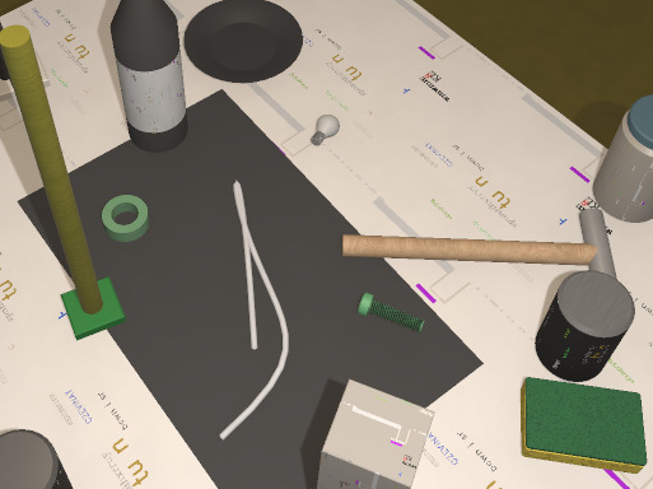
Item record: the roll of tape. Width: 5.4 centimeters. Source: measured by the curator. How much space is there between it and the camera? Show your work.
True span = 5.4 cm (given)
Endpoints: (102, 218), (148, 218)
Apparent span = 148 - 102 = 46 px
Focal length: about 950 px
Distance from the camera = focal length * true span / apparent span = 950 * 5.4 / 46 = 111.5 cm
